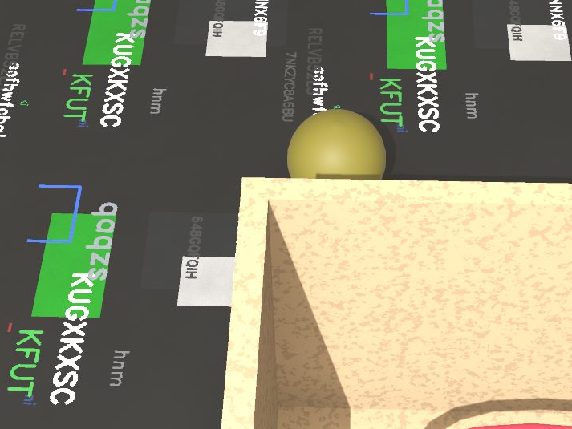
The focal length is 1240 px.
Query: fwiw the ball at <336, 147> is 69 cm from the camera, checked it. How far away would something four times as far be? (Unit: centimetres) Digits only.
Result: 276
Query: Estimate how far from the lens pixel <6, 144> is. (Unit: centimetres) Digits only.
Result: 77
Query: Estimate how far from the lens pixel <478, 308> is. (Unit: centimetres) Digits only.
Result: 57
